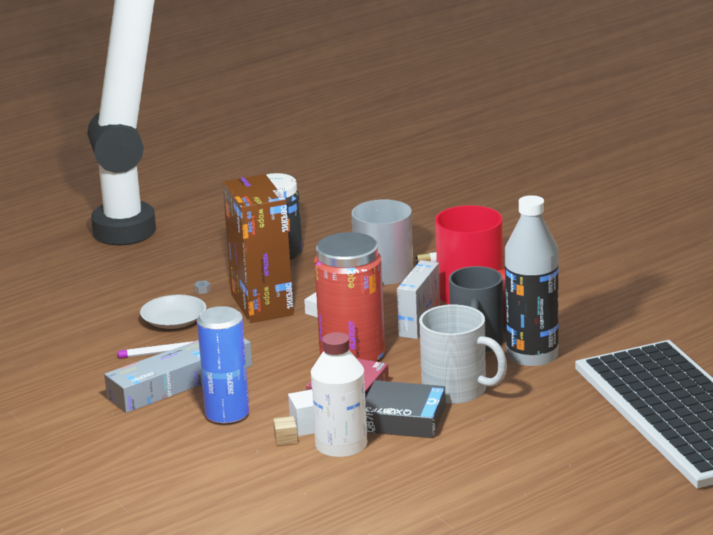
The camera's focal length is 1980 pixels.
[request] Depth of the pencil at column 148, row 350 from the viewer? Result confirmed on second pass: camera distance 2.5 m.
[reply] 2.5 m
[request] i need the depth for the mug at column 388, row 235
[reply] Roughly 2.63 m
